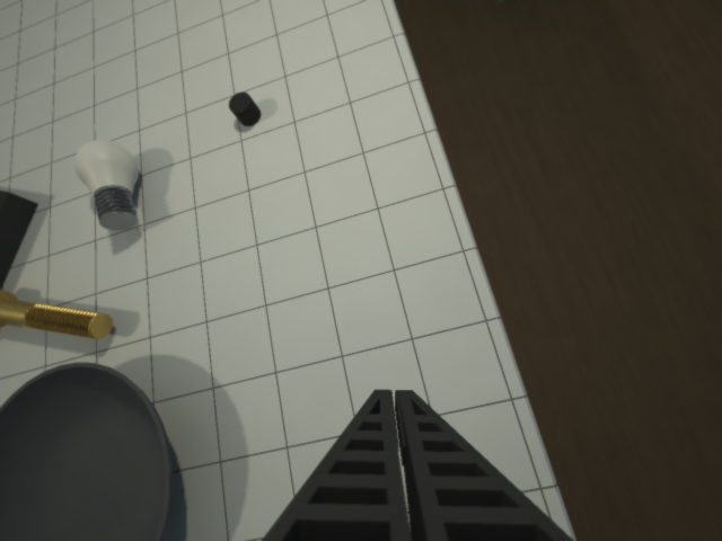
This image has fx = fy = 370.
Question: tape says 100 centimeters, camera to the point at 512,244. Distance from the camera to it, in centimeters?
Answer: 100

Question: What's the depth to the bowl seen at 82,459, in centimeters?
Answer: 26

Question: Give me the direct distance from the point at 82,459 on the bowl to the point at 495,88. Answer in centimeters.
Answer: 126.4

